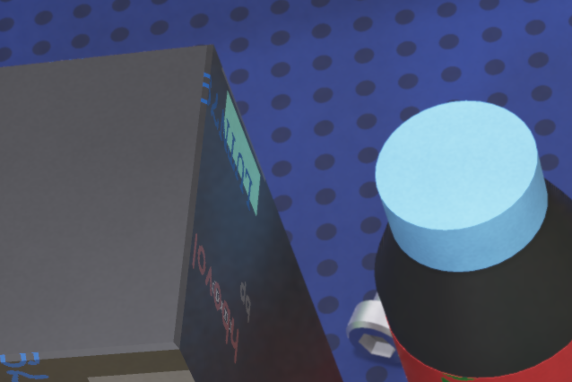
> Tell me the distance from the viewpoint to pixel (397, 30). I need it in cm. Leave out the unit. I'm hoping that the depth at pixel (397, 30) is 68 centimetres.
60.5
